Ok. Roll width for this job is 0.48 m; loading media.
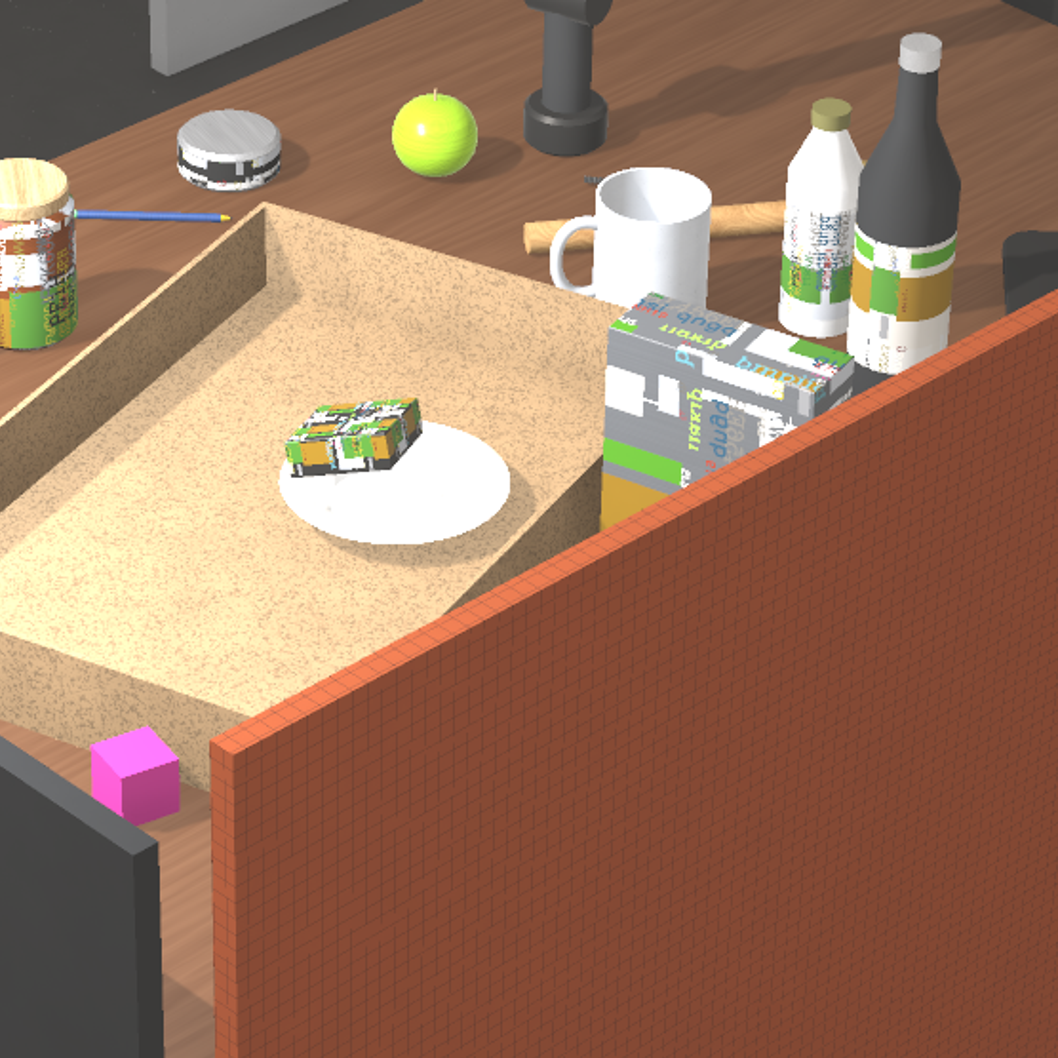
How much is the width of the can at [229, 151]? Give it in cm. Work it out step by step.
Distance from the camera ~ 386.6 cm
Opposite edges: (177, 151), (280, 151)
Size in the image = 280 - 177 = 103 px
Focal length ~ 4730 px
Actual size = distance from the camera * size in the image / focal length = 386.6 * 103 / 4730 = 8.4 cm
